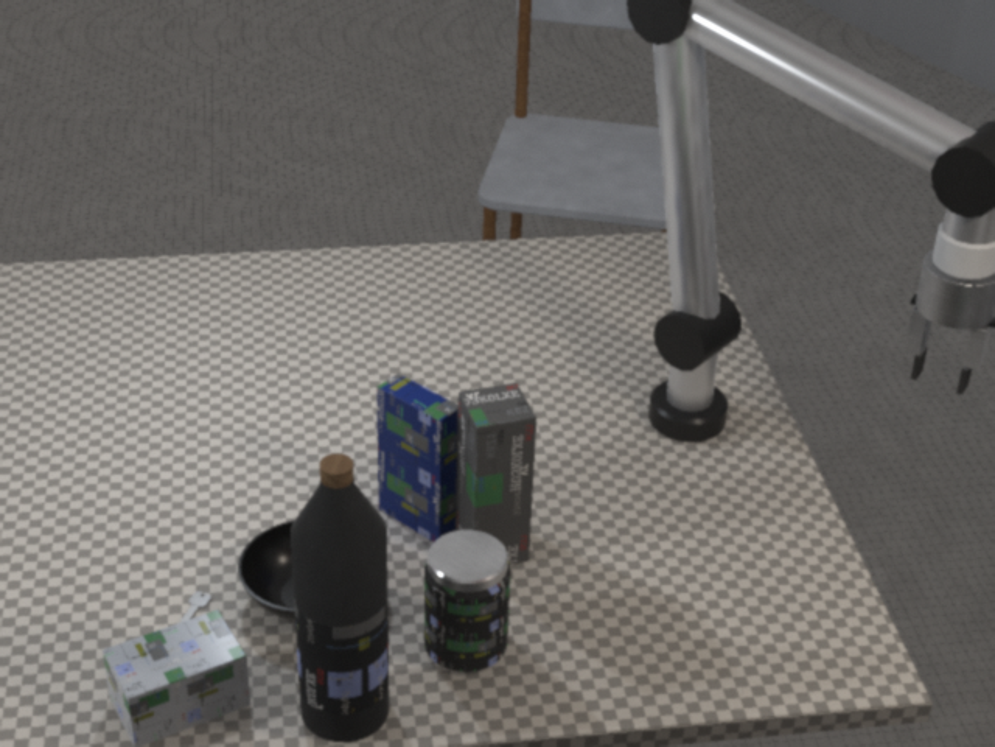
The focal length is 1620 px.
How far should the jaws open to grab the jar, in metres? Something like 0.08 m.
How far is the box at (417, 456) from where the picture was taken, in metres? The camera is 1.77 m from the box at (417, 456).
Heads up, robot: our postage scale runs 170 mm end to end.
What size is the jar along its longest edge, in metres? Around 0.14 m long.
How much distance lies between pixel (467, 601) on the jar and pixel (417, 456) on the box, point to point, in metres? I get 0.23 m.
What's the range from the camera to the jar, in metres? Roughly 1.59 m from the viewpoint.
